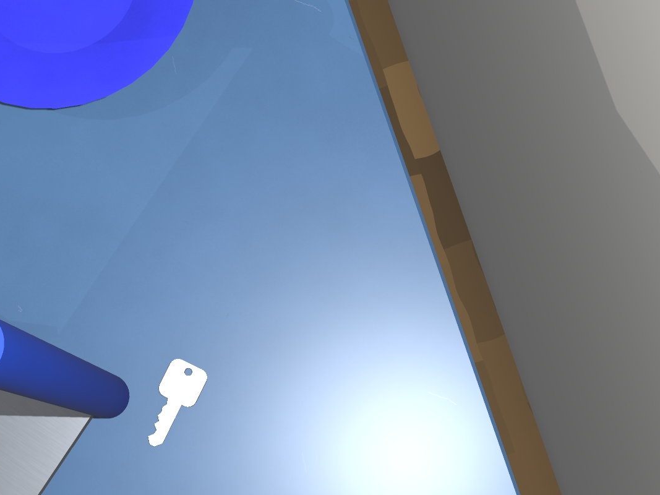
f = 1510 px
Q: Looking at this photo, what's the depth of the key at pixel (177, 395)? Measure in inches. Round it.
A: 29
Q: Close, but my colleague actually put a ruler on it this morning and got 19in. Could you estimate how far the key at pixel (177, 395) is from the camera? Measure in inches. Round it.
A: 19
